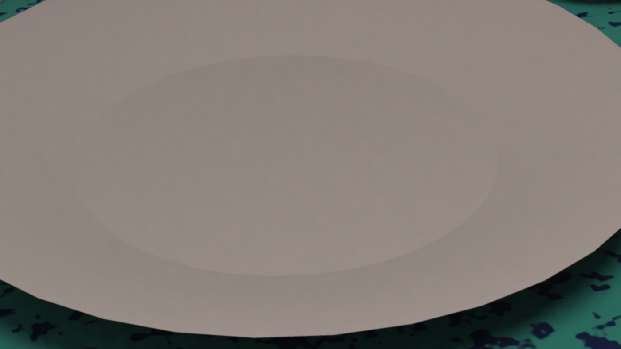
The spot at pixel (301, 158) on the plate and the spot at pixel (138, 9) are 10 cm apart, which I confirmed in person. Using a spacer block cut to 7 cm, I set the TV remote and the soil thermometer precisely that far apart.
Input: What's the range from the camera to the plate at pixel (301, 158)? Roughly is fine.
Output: 54 cm
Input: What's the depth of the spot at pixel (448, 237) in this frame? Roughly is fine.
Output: 50 cm
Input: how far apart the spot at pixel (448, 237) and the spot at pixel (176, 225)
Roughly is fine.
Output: 8 cm
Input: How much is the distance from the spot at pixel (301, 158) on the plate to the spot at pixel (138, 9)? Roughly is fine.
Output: 10 cm
